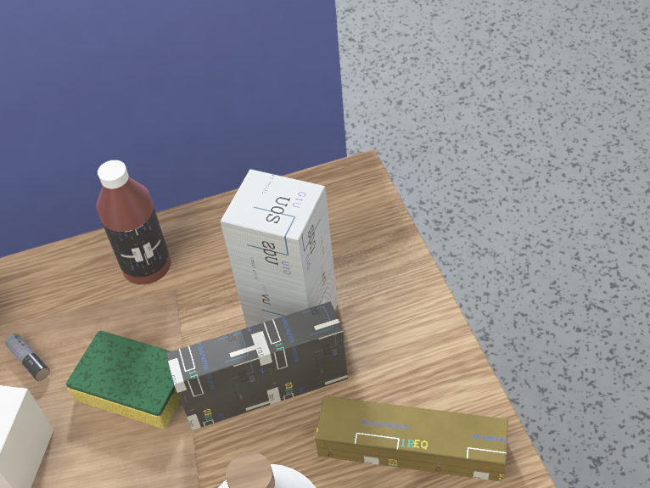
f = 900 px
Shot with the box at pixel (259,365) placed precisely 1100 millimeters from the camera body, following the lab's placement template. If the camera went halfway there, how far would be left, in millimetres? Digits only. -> 550
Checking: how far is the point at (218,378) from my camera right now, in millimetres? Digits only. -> 1093
